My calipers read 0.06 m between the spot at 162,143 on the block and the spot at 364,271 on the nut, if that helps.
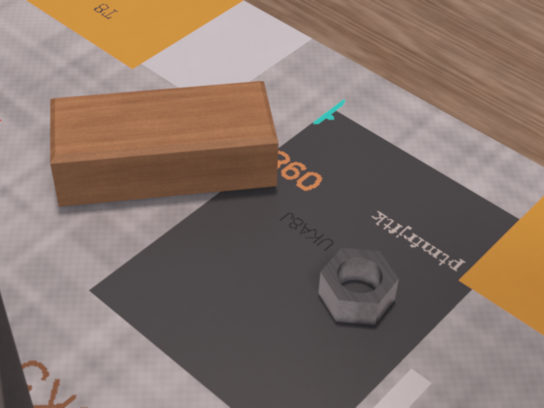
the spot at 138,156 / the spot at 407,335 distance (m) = 0.08
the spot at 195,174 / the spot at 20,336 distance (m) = 0.061
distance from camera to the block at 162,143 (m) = 0.244
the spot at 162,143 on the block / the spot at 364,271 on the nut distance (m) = 0.06
